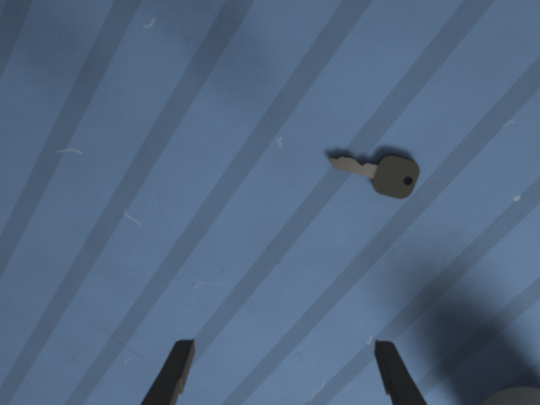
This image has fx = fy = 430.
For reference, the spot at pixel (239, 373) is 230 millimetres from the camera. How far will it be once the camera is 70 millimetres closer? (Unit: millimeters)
160 millimetres
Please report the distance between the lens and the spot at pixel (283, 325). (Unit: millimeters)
215 millimetres
